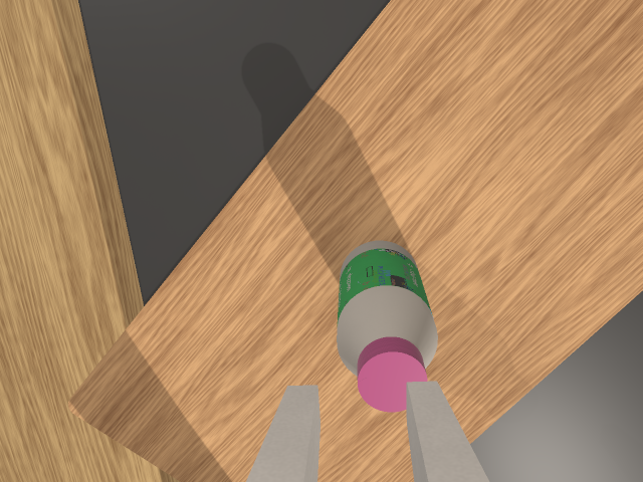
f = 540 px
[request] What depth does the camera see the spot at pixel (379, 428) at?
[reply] Roughly 37.8 cm.
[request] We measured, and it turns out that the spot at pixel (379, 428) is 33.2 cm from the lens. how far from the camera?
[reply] 33.2 cm.
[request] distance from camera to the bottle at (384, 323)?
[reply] Roughly 21.6 cm.
